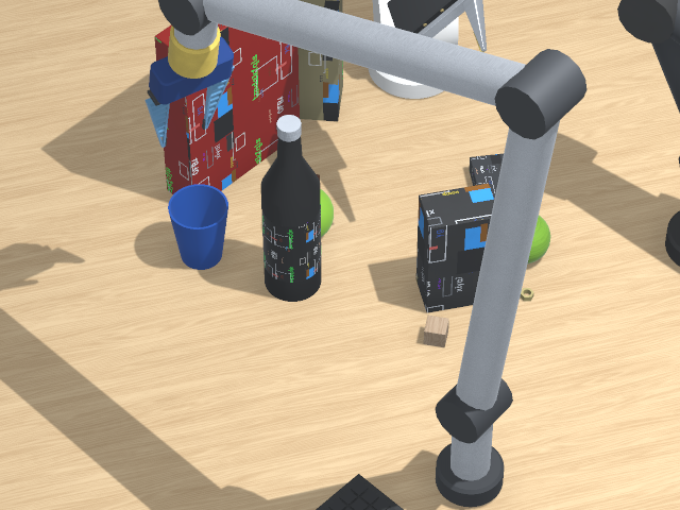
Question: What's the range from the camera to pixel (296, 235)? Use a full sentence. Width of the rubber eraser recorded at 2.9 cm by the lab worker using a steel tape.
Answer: In camera coordinates, pixel (296, 235) has a depth of 314 cm.

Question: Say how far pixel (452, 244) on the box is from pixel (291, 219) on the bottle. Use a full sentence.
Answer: Measured in 3D, the distance from pixel (452, 244) on the box to pixel (291, 219) on the bottle is 21 cm.

